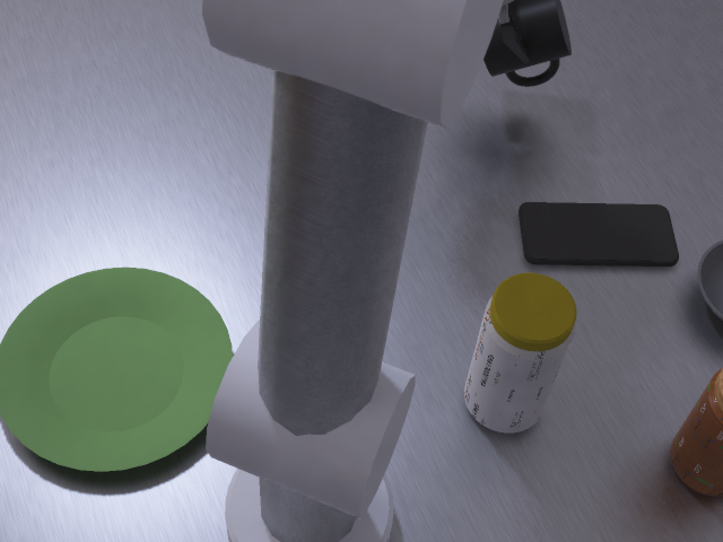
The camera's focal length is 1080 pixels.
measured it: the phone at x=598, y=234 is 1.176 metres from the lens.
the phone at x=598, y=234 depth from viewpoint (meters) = 1.176
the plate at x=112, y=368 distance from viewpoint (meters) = 1.054
